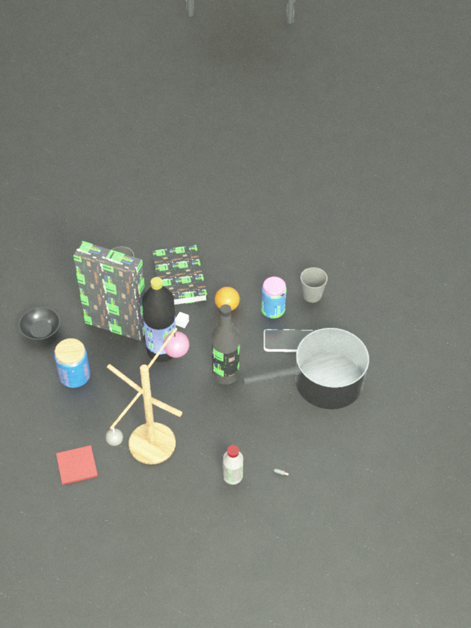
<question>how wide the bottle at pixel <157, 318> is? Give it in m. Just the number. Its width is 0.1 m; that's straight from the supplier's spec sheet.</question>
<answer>0.1</answer>
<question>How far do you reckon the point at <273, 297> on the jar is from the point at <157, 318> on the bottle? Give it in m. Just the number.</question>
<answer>0.4</answer>
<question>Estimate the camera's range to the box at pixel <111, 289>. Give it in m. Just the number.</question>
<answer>3.3</answer>
